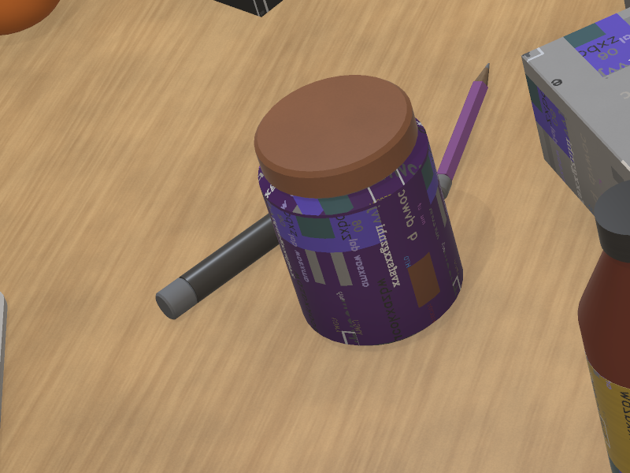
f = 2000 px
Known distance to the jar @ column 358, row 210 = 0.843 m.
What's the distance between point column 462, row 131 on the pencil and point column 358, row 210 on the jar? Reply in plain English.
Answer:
The vector from point column 462, row 131 on the pencil to point column 358, row 210 on the jar has a length of 0.162 m.
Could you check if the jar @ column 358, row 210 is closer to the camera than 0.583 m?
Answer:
No
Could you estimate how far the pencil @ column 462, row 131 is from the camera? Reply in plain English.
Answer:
In camera coordinates, the pencil @ column 462, row 131 has a depth of 0.99 m.
